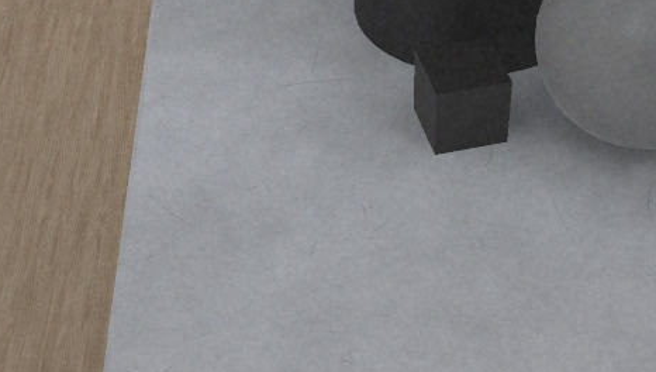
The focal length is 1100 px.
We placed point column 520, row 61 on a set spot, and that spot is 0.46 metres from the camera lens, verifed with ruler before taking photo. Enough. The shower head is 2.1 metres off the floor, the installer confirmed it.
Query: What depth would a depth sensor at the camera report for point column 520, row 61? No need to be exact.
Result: That's 0.46 metres.
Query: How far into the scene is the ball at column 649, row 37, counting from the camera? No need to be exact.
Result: The camera is 0.37 metres from the ball at column 649, row 37.
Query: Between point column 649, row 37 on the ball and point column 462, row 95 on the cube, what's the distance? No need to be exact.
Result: Straight line: 0.07 metres.
